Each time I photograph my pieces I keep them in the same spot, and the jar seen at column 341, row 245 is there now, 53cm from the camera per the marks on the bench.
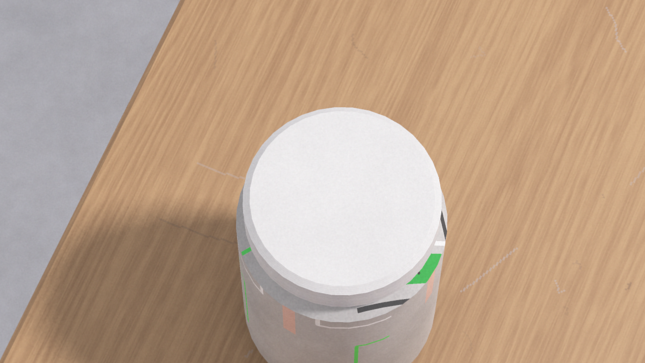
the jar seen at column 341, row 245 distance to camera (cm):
53
